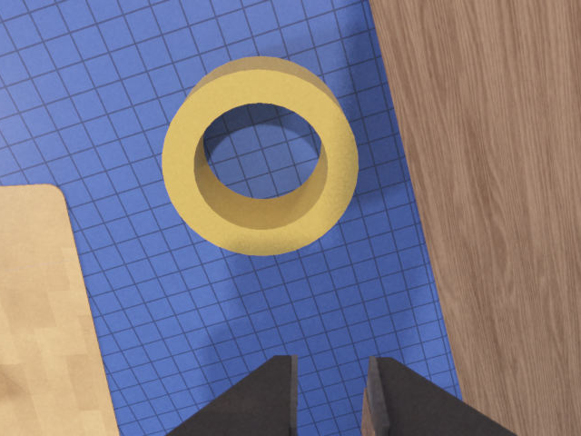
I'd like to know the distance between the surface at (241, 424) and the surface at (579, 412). 1.564 meters
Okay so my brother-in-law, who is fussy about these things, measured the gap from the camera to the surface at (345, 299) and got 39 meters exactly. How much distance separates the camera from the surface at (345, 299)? Roughly 0.409 meters. The 39 meters figure must have the wrong number or unit.
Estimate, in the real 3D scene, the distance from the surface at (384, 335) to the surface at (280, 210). 0.142 meters
